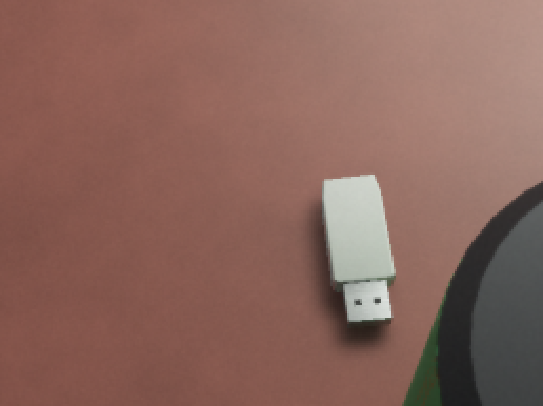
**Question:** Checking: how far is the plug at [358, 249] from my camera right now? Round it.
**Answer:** 10 inches.

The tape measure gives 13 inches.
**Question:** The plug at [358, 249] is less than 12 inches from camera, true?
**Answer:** No.

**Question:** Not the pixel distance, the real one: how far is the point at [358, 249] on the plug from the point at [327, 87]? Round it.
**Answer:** 3 inches

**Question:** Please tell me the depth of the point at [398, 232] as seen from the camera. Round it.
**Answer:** 14 inches.

